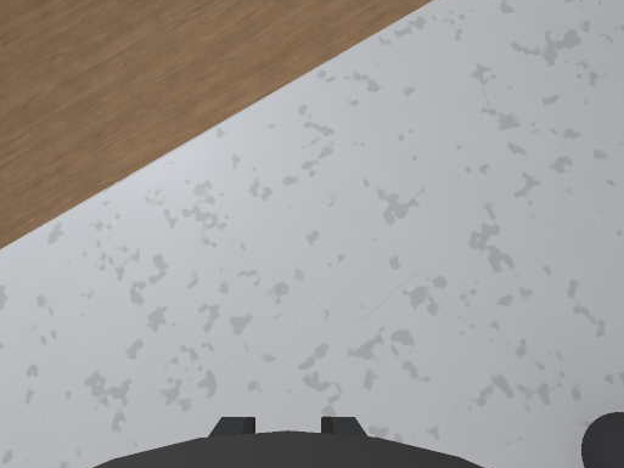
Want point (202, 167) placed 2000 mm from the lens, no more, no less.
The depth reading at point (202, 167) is 155 mm.
